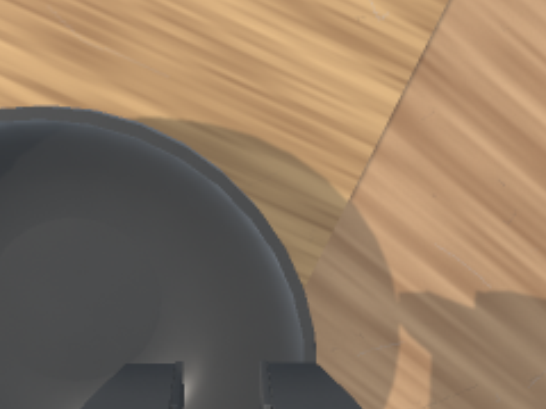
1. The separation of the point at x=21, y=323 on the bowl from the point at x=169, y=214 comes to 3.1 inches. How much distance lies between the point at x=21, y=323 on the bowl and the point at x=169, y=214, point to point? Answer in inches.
3.1 inches
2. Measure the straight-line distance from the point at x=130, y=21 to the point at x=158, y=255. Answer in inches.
About 3.8 inches
